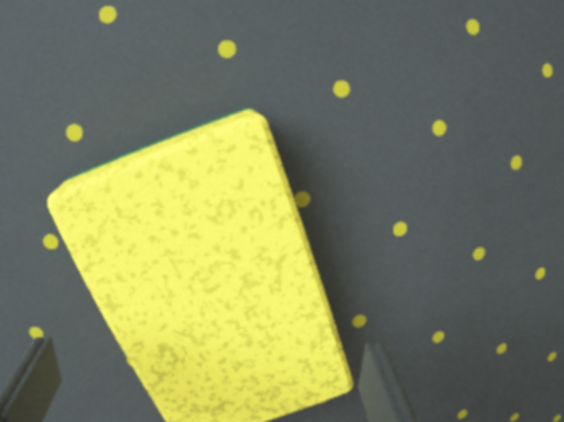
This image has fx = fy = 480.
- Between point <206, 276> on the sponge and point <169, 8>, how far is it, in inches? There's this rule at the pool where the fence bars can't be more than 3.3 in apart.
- around 3.6 in
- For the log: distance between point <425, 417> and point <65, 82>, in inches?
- around 9 in
